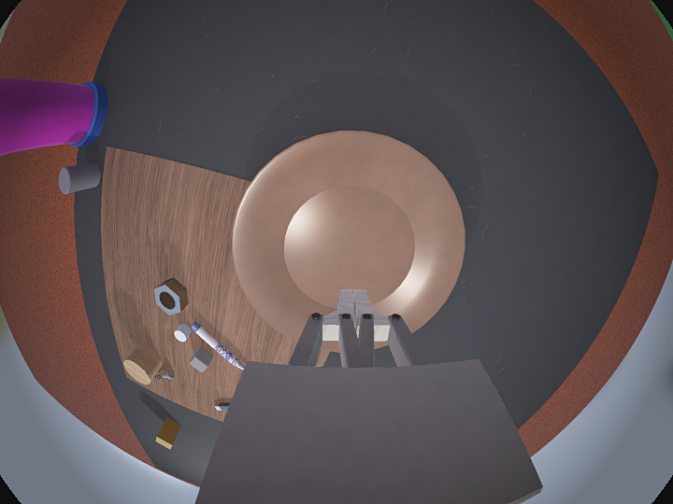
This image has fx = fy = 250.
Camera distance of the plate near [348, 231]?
9.6 inches
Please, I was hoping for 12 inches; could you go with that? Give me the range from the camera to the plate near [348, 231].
9.6 inches
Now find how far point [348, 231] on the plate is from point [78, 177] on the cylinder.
13.1 inches
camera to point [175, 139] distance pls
8.2 inches
